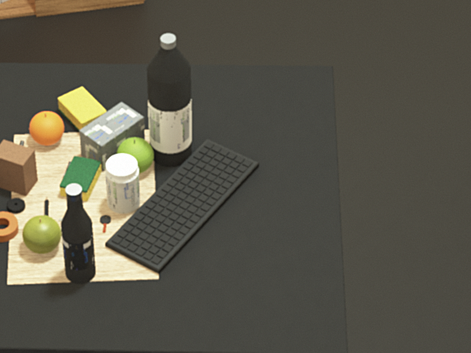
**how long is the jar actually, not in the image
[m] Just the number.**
0.12

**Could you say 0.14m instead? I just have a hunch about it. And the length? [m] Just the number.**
0.12

